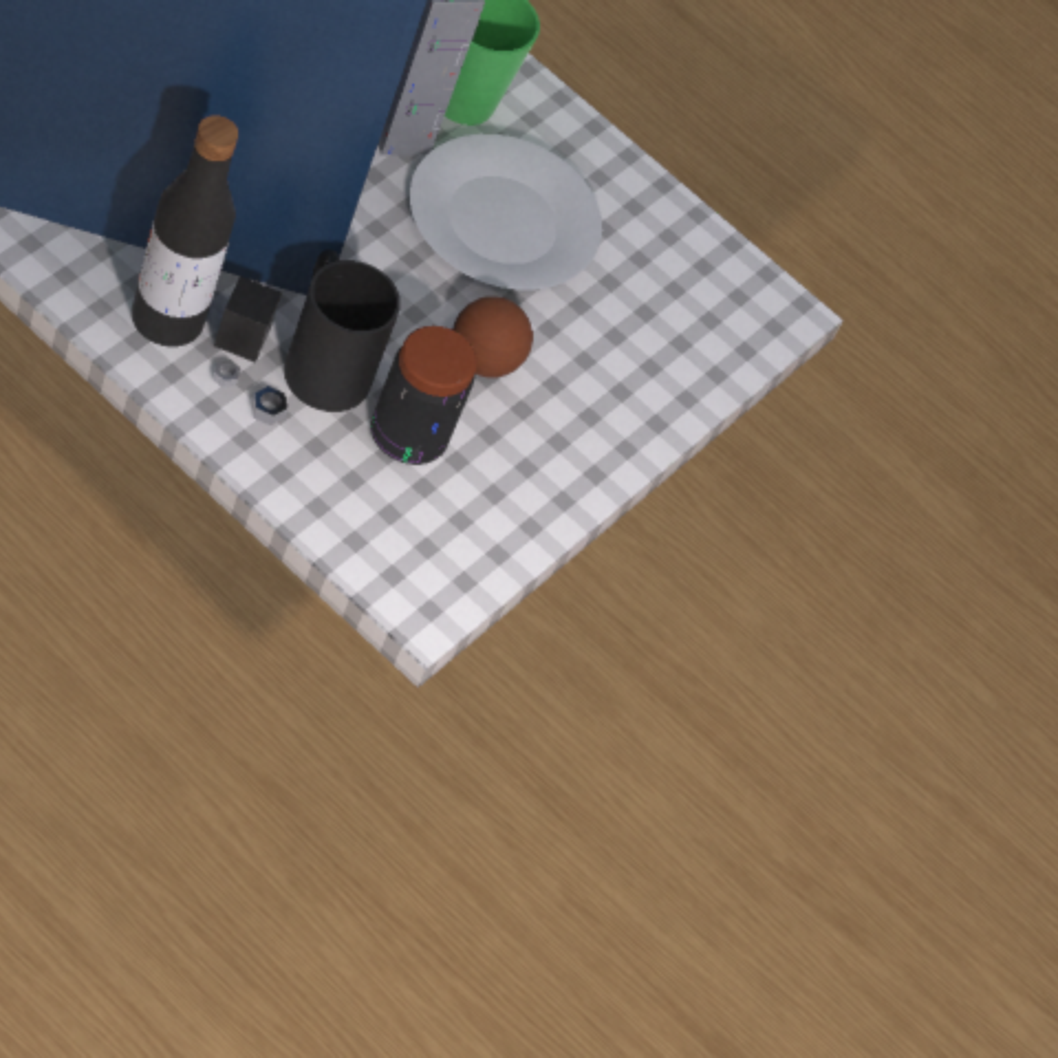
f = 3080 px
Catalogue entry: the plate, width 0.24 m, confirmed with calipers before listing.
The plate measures 0.24 m across.
